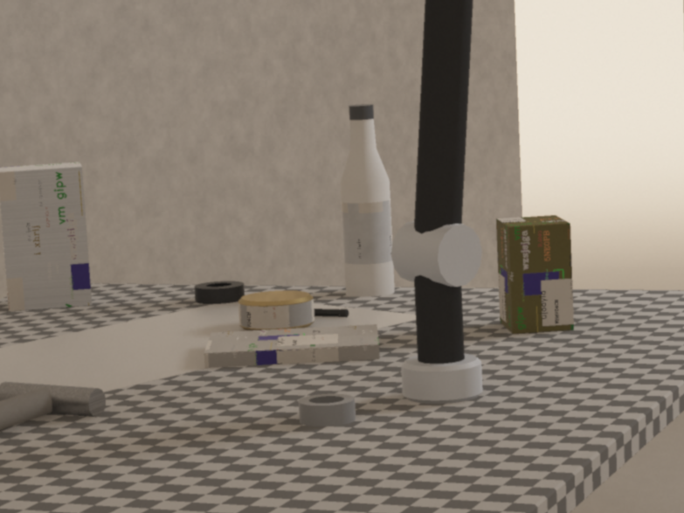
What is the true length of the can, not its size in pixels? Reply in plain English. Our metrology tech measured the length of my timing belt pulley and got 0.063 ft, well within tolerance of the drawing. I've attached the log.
The overall length of the can works out to 0.3 ft.
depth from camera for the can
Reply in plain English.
Measured from the camera, the can is 7.7 ft away.
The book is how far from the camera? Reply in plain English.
The book sits 7.2 ft from the camera.
